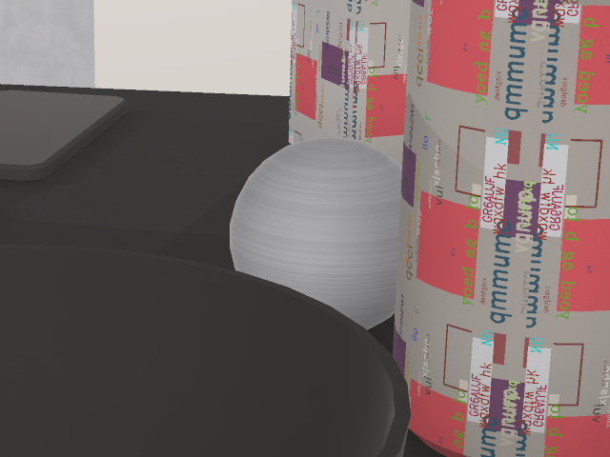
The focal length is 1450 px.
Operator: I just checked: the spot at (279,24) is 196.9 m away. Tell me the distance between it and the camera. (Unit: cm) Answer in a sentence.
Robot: 196.9 m can't be right. It looks like about 196.9 cm.
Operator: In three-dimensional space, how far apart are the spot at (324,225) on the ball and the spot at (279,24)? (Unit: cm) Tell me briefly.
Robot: 154.5 cm or so.
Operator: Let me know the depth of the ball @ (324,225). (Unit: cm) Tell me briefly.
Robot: 44.9 cm from the camera.
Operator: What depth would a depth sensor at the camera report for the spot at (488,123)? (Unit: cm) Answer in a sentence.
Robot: I'd say 36.2 cm.
